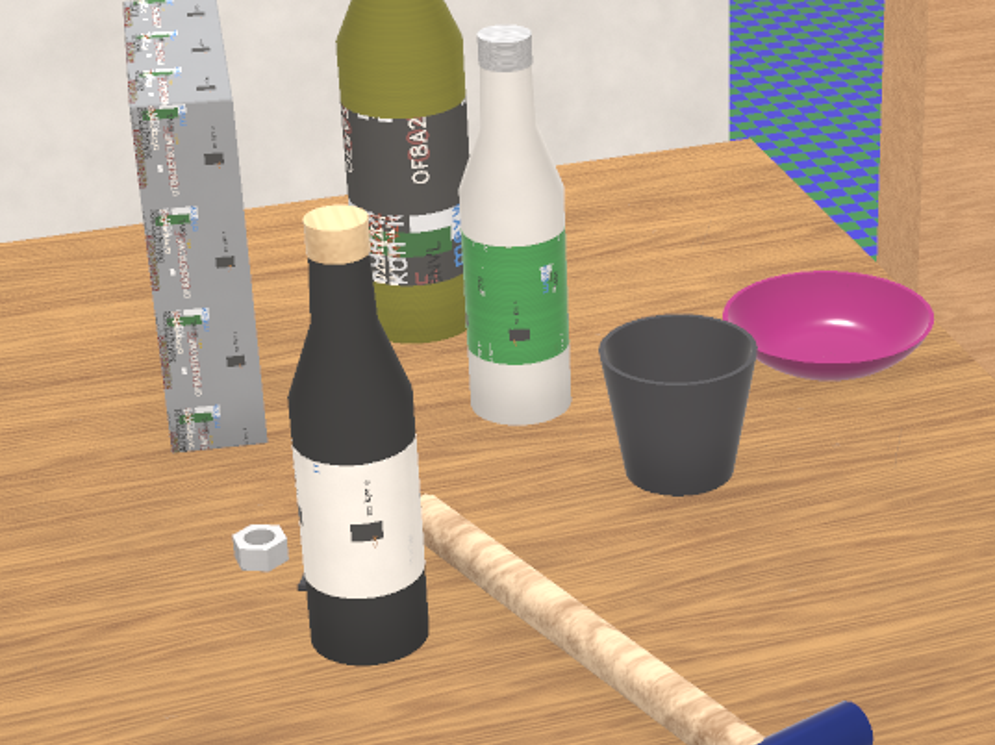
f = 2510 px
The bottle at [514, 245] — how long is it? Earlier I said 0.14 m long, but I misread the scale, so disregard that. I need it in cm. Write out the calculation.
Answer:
Distance: about 143.5 cm
Opposite edges: (504, 24), (520, 422)
Size in the image = sqrt((520 - 504)^2 + (422 - 24)^2) = 398 px
Physical size = distance * size in the image / focal length = 143.5 * 398 / 2510 = 22.8 cm
